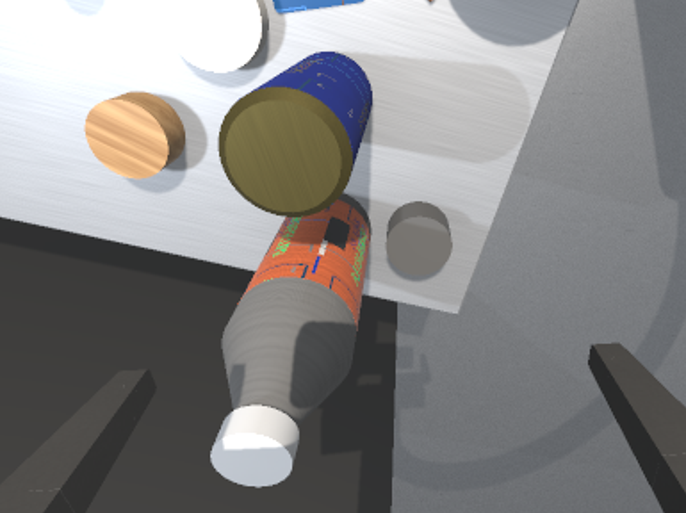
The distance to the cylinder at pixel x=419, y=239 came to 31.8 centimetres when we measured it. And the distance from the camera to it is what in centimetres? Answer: 31.8 centimetres.
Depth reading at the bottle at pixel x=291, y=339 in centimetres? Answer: Roughly 20.7 centimetres.
